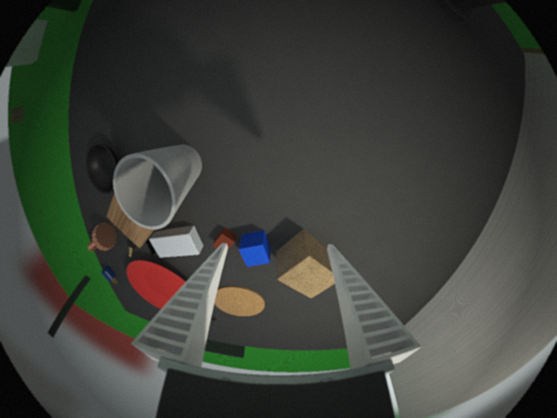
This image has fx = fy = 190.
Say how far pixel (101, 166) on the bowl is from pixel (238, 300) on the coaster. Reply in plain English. Estimated: 336 mm.
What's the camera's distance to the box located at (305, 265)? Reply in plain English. It's 215 mm away.
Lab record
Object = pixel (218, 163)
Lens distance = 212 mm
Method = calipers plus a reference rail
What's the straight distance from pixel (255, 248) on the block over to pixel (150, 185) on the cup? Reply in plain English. Straight line: 144 mm.
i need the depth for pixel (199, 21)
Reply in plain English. 127 mm from the camera.
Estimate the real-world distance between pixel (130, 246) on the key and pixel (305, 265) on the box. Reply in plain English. Straight line: 305 mm.
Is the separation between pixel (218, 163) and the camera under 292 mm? yes
